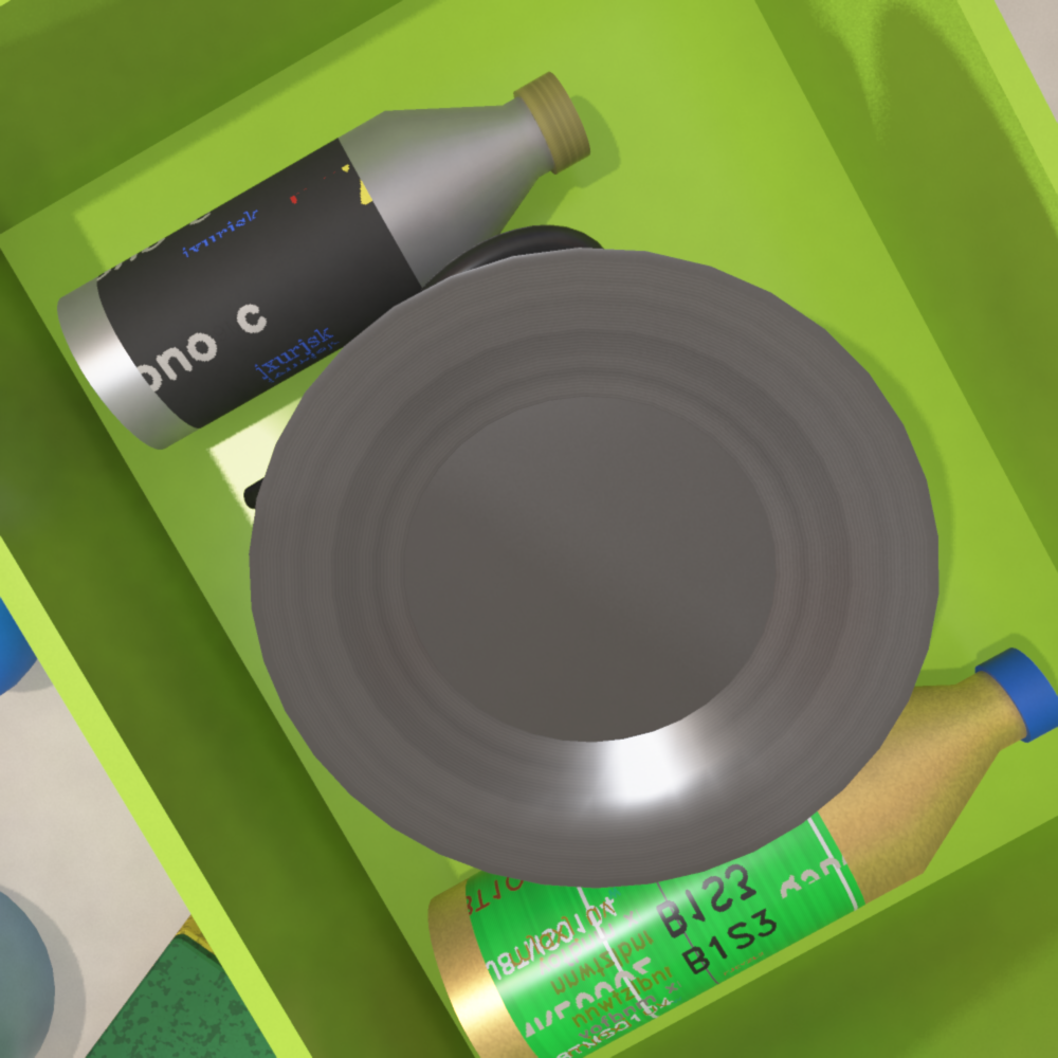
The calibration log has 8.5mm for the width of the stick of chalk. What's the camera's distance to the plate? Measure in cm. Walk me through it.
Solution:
True size ≈ 19.1 cm
Opposite edges: (250, 568), (937, 568)
Size in the image = 937 − 250 = 687 px
Focal length ≈ 1060 px
Distance = focal length × true size ÷ size in the image = 1060 × 19.1 ÷ 687 = 29.5 cm
